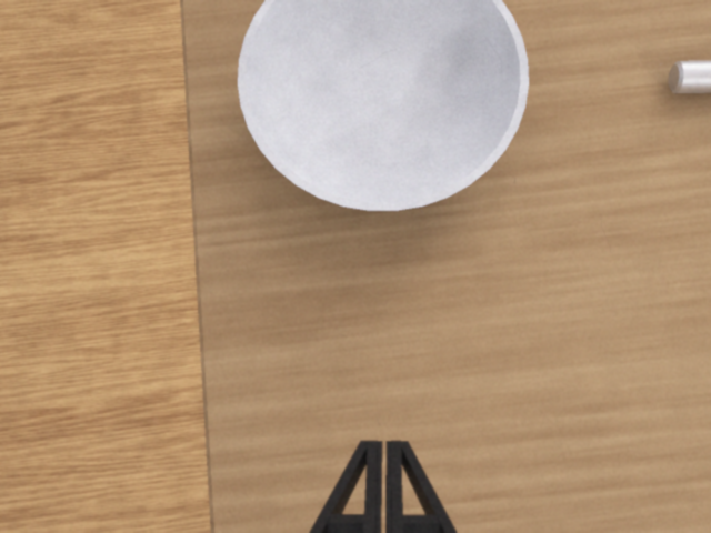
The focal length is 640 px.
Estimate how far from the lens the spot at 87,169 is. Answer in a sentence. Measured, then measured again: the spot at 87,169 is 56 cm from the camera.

No need to estimate: it's 56 cm.

